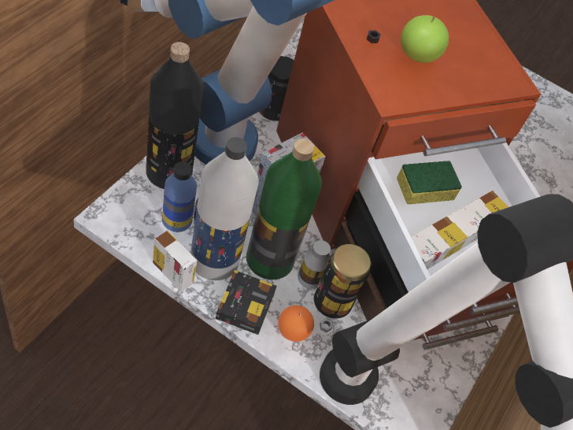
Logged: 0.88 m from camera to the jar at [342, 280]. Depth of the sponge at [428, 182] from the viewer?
That's 0.89 m.
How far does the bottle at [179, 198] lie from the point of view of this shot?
Depth: 0.93 m.
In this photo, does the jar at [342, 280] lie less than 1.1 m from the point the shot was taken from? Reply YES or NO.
YES
